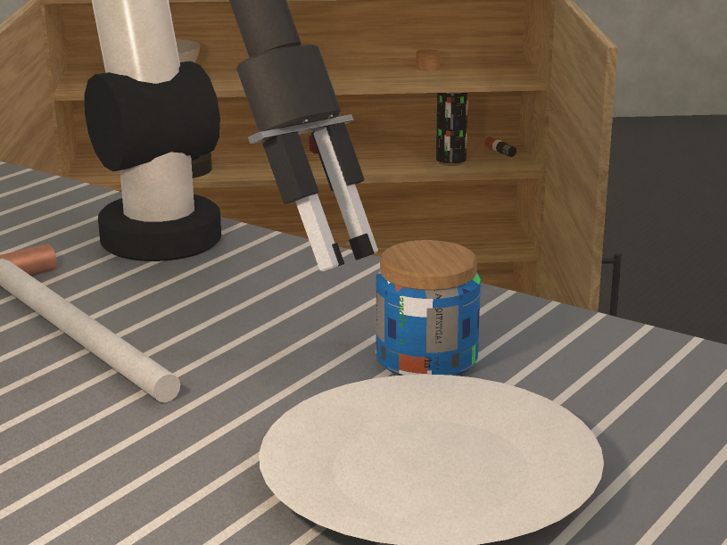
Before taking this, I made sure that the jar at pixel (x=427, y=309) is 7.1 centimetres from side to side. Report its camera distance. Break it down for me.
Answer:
Actual span = 7.1 cm (given)
Opposite edges: (376, 307), (479, 307)
Span in the image = 479 - 376 = 103 px
Focal length ≈ 1330 px
Depth = focal length · actual span / span in the image = 1330 · 7.1 / 103 = 91.7 cm
